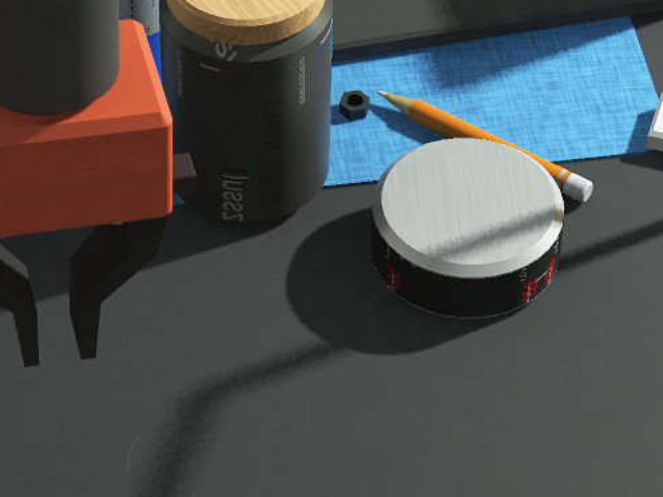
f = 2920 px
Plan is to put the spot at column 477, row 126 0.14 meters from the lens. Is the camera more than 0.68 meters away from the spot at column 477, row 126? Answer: Yes.
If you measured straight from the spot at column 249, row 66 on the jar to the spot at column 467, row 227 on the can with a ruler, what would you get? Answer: About 0.12 meters.
